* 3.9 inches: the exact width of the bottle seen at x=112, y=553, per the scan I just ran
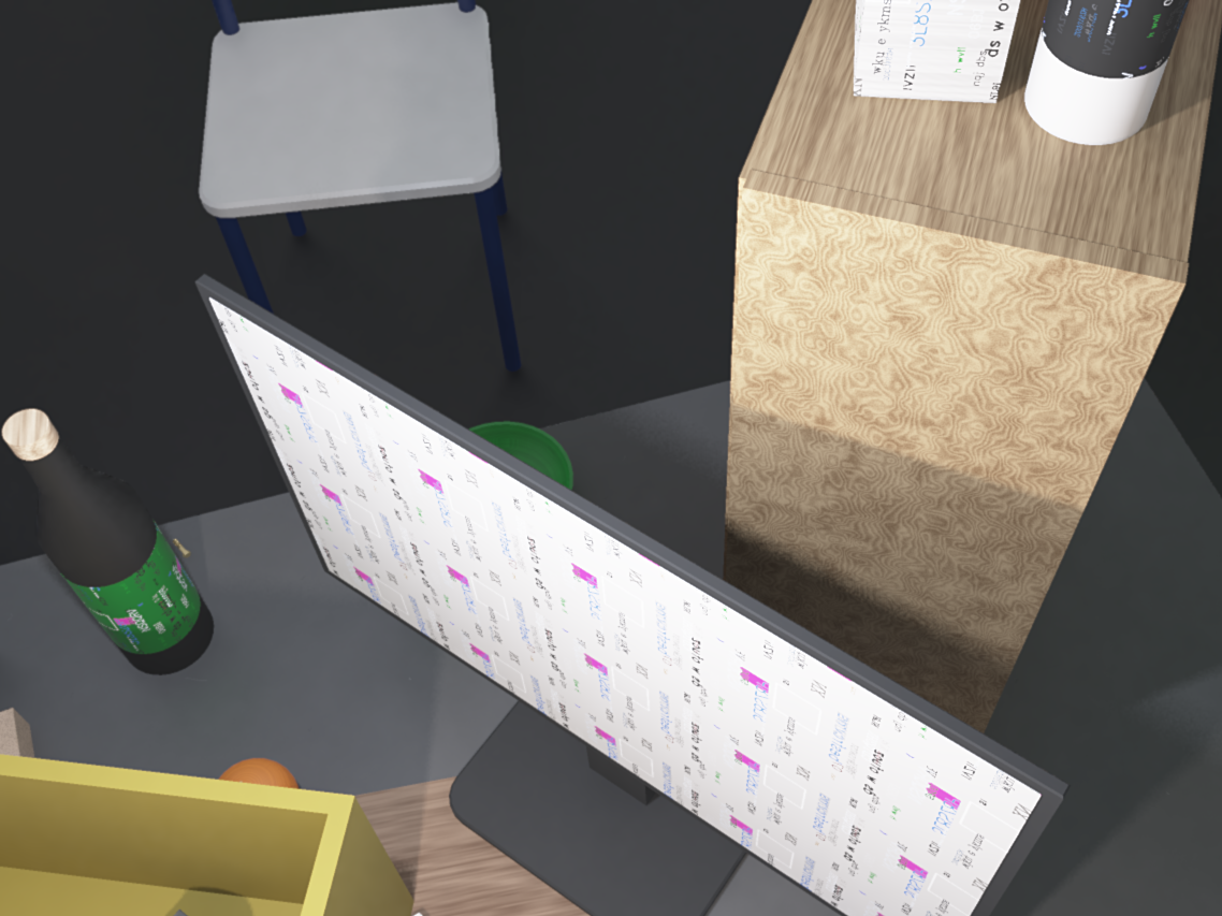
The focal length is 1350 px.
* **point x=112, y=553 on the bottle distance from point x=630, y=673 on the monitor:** 21.3 inches
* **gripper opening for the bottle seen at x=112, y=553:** 3.9 inches
